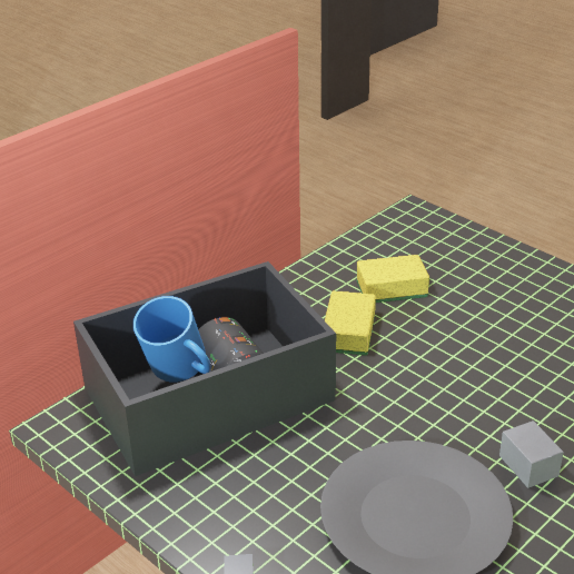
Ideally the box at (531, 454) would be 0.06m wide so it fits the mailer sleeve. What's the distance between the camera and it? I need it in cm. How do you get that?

Actual size ≈ 8.0 cm
Endpoints: (509, 429), (552, 477)
Apparent size = √((552 − 509)² + (477 − 429)²) = 64 px
Focal length ≈ 1020 px
Depth = focal length × actual size / apparent size = 1020 × 8.0 / 64 = 127.5 cm
